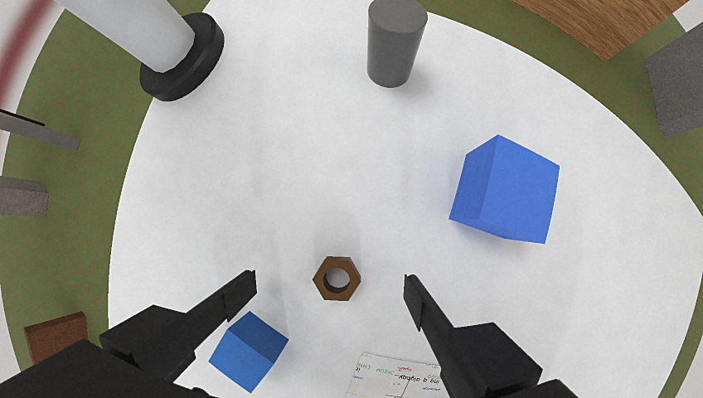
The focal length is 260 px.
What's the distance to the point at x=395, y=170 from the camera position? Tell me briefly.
About 166 millimeters from the camera.

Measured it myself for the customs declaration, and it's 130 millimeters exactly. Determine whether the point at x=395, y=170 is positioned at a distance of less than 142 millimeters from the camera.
Yep.

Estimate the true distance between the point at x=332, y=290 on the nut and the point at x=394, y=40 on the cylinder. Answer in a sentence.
I get 116 millimeters.

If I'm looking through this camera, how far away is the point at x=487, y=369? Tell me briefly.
Depth: 37 millimeters.

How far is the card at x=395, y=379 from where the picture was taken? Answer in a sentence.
The depth is 121 millimeters.

